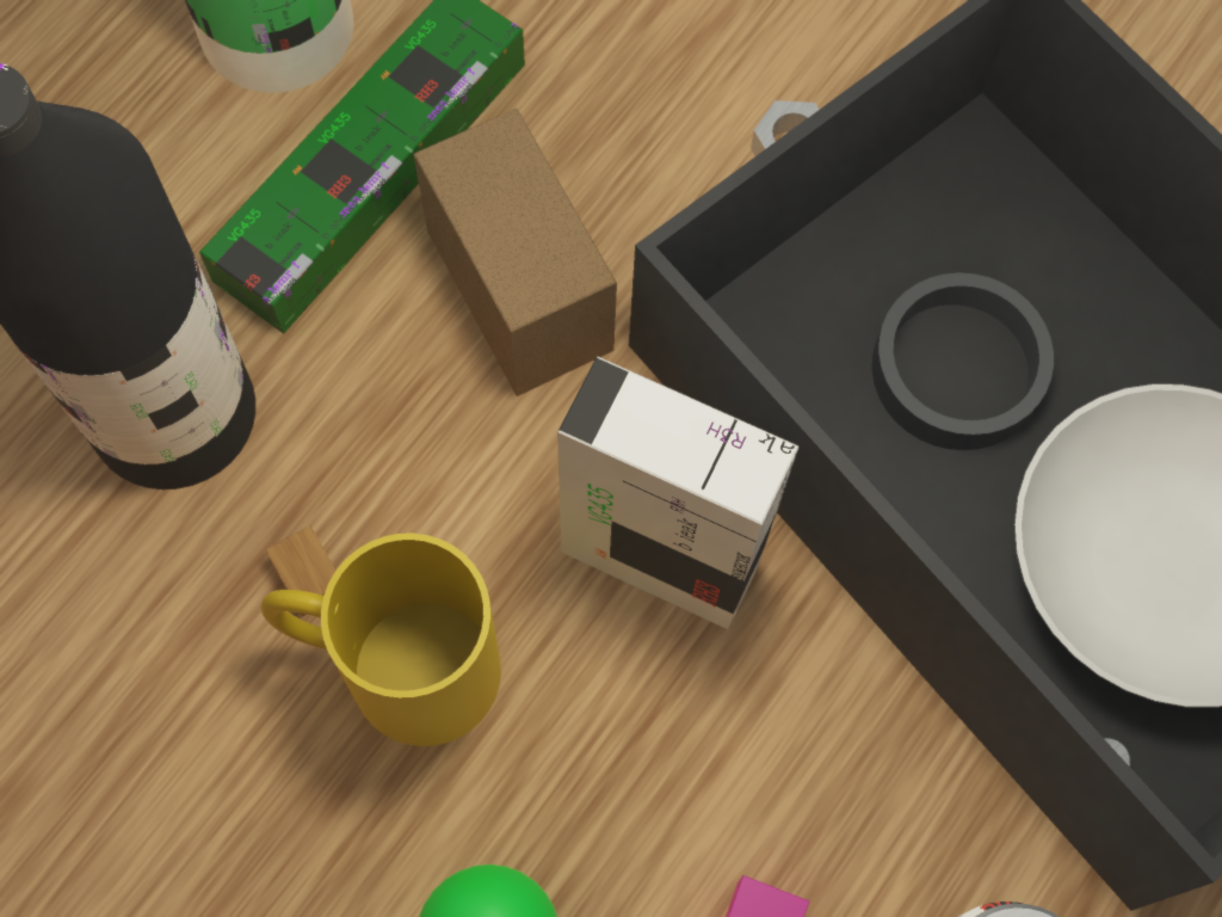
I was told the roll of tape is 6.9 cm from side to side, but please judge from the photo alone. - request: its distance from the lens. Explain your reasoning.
Physical span ~ 9.0 cm
Endpoints: (880, 329), (1043, 394)
Apparent span = sqrt((1043 - 880)**2 + (394 - 329)**2) = 175 px
Focal length ~ 1790 px
Depth = focal length * physical span / apparent span = 1790 * 9.0 / 175 = 92.1 cm
